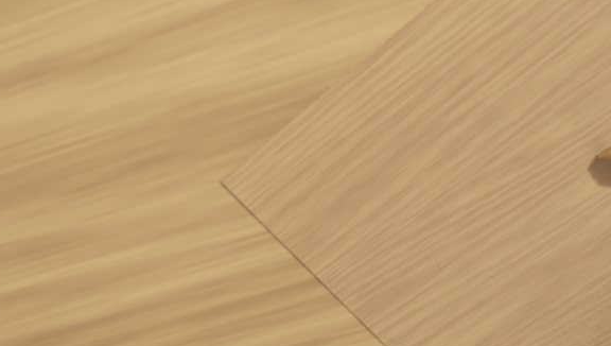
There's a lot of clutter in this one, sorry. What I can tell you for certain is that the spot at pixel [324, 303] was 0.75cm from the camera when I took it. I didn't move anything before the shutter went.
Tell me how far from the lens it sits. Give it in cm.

Roughly 19cm. The 0.75cm figure must have the wrong number or unit.

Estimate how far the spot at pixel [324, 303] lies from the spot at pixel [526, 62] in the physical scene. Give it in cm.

11cm

